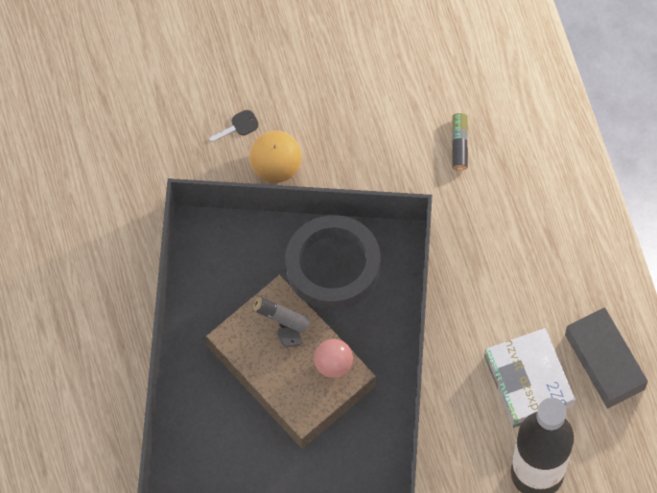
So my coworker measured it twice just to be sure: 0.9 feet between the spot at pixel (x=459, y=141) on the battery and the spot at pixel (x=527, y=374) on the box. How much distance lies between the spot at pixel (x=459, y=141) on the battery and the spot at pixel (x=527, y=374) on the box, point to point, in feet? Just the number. 0.9
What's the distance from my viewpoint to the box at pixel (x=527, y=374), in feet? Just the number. 9.3
